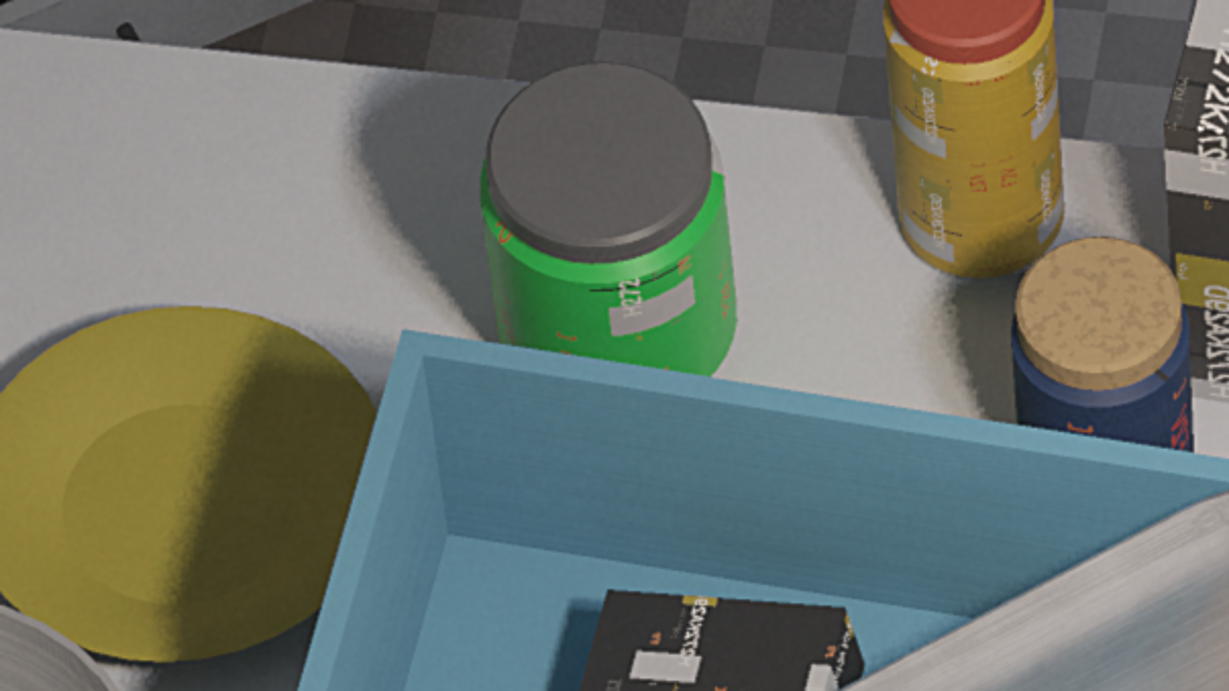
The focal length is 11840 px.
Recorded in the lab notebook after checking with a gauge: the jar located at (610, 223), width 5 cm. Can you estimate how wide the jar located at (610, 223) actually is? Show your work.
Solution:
True size = 5.0 cm (from the question)
There's nothing to calculate: the width is 5.0 cm.
